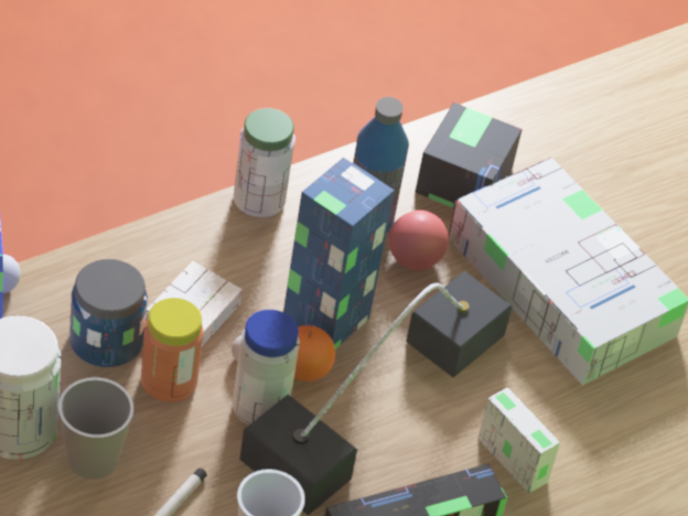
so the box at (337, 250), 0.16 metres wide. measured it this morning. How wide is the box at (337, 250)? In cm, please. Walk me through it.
Real span = 16.0 cm, as given
There's nothing to calculate: the width is 16.0 cm.
